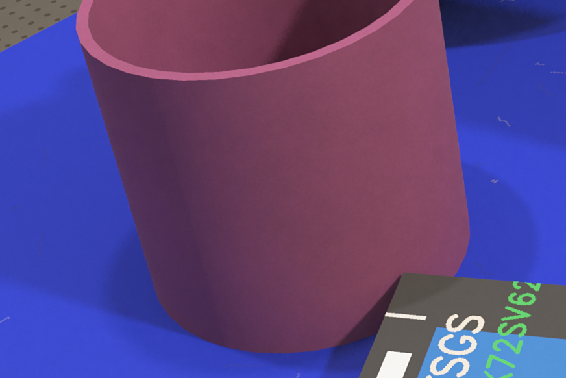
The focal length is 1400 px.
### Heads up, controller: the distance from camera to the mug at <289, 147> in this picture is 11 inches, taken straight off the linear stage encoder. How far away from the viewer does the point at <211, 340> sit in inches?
12.5 inches

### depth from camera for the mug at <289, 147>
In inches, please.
11 inches

